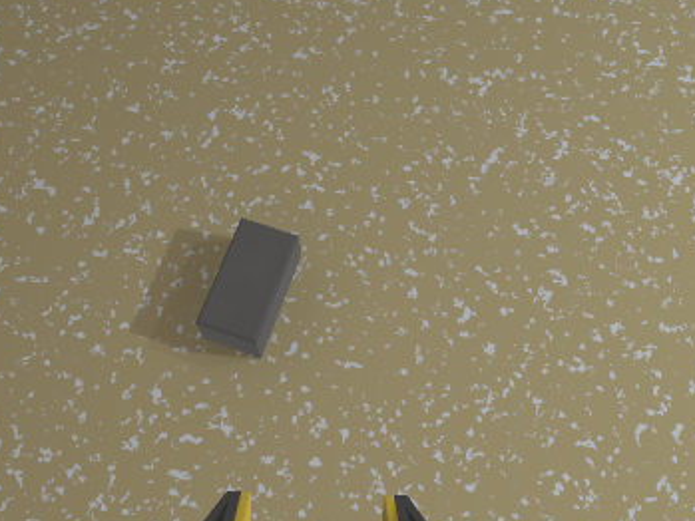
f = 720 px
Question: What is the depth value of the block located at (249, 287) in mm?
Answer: around 306 millimeters

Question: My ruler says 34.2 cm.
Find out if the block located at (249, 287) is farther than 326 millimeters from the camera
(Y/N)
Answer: Y

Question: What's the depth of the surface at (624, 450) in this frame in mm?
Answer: around 349 millimeters

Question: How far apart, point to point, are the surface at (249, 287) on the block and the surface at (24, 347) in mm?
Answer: around 122 millimeters

